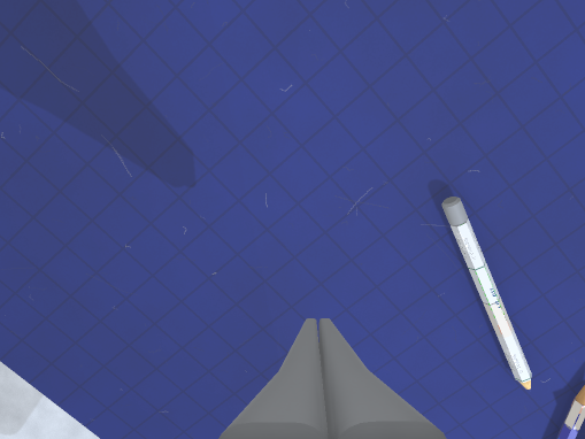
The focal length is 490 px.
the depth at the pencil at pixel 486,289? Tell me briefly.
Depth: 216 millimeters.

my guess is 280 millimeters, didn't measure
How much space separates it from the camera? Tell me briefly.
Roughly 216 millimeters from the viewpoint.

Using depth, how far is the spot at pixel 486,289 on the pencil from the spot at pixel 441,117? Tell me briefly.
78 millimeters

